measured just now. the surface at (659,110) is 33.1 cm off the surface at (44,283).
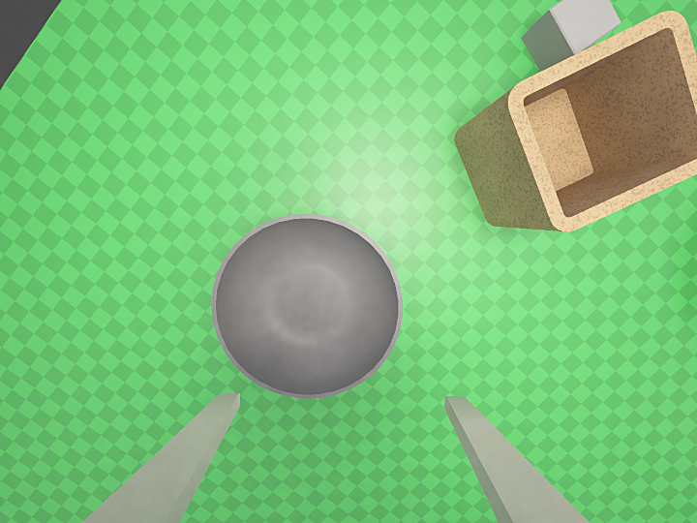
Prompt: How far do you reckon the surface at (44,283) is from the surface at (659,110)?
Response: 33.1 cm.

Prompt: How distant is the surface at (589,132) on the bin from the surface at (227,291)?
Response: 21.6 cm.

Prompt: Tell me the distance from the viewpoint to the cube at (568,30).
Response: 14.8 cm.

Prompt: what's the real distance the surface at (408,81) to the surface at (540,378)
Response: 19.9 cm.

